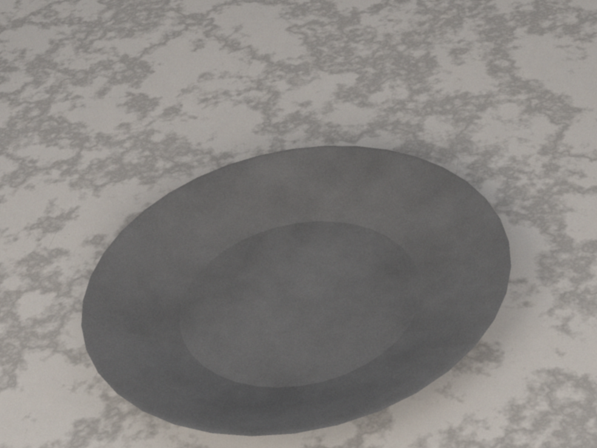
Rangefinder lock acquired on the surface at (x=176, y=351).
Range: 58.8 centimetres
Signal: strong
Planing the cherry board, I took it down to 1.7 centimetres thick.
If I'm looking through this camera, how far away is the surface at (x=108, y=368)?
56.6 centimetres

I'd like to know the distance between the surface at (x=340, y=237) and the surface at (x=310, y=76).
17 centimetres

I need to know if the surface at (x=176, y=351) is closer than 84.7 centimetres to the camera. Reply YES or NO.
YES

